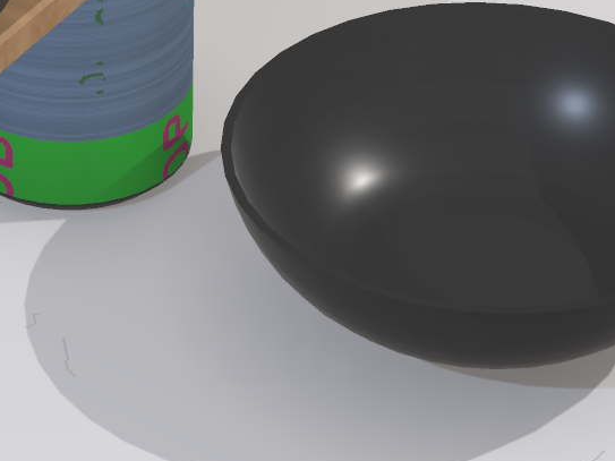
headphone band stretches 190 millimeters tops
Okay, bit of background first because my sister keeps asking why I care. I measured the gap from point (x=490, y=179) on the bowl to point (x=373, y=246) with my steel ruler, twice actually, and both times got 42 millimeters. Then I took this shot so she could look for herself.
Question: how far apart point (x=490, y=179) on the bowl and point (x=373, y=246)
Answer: 42 millimeters

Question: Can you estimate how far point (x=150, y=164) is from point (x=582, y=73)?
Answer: roughly 117 millimeters

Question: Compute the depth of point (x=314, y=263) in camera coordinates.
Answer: roughly 1034 millimeters

